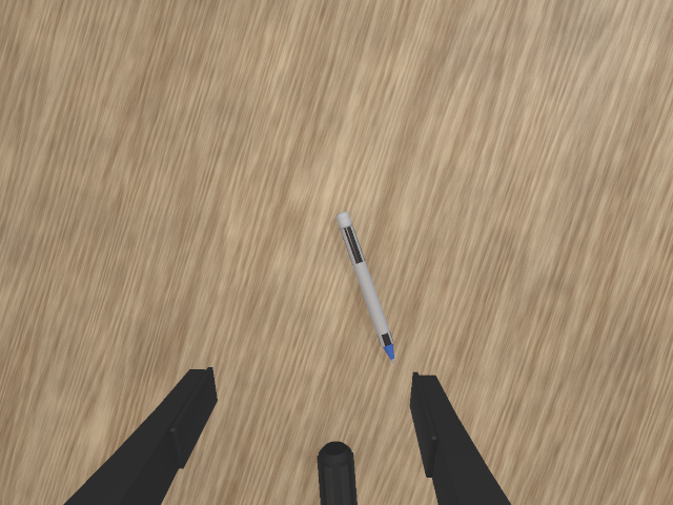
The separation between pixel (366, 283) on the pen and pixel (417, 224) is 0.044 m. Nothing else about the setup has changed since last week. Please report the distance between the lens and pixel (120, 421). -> 0.198 m
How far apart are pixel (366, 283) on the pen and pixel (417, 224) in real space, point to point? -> 0.044 m
